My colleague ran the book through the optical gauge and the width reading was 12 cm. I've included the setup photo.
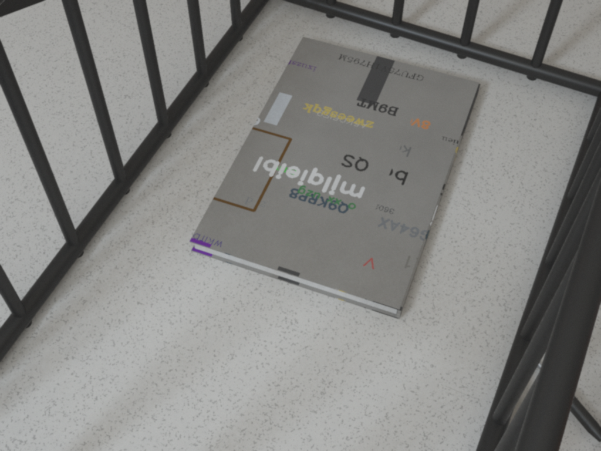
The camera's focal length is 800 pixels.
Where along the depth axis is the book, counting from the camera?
Relative to the camera, the book sits at a depth of 46.3 cm.
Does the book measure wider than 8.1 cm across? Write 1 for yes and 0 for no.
1
